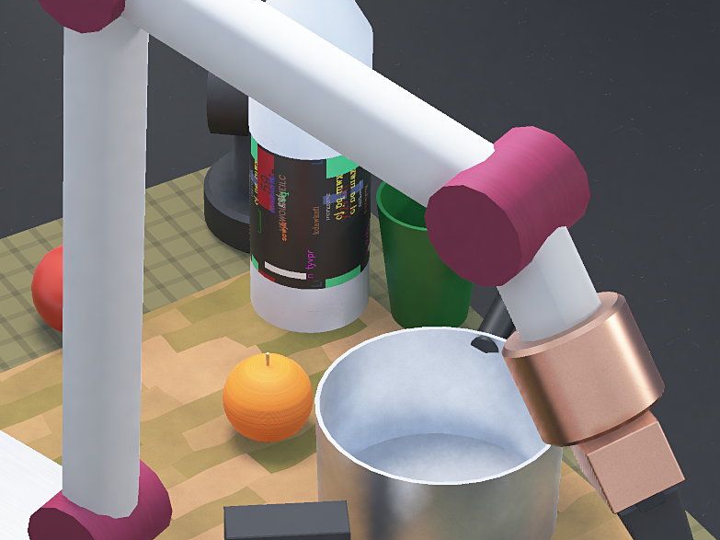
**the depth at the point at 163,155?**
4.35 meters

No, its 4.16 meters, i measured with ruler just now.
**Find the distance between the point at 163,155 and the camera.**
4.16 meters

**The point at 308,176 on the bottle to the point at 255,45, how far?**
0.6 meters

